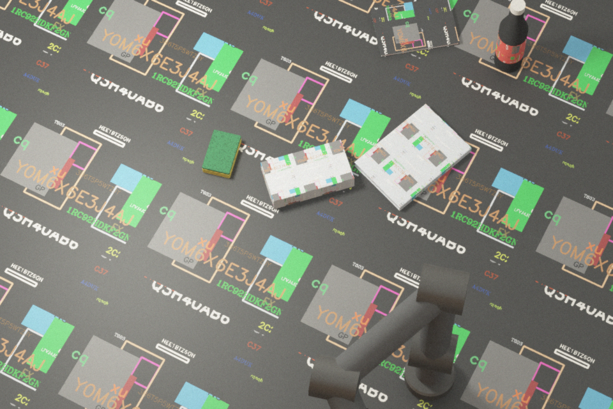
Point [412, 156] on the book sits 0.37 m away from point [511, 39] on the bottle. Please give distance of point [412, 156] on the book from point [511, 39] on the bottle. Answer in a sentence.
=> I get 0.37 m.
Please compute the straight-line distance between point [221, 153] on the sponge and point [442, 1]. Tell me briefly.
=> 0.7 m
